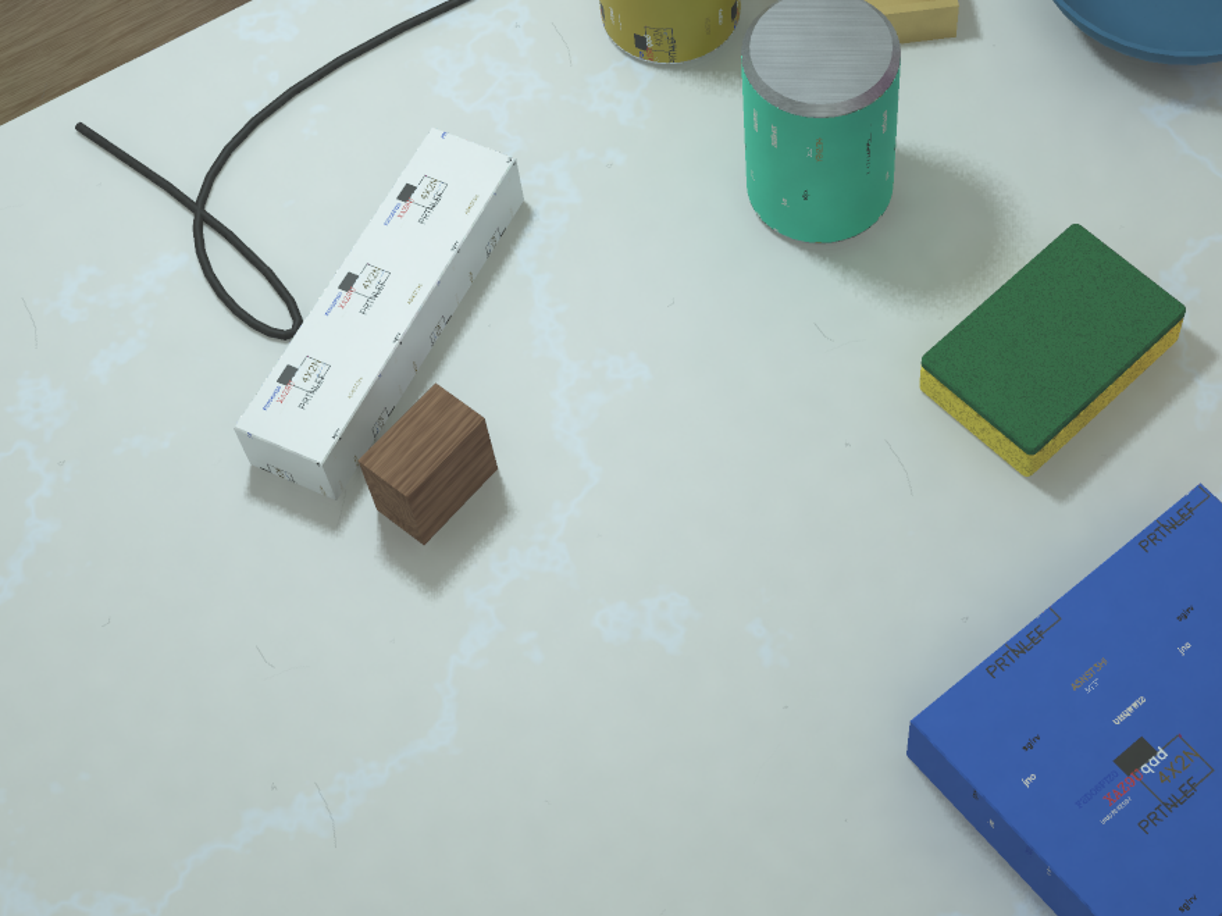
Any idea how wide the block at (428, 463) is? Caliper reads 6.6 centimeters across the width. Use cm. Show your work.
Real span = 6.6 cm (from the question)
There's nothing to calculate: the width is 6.6 cm.
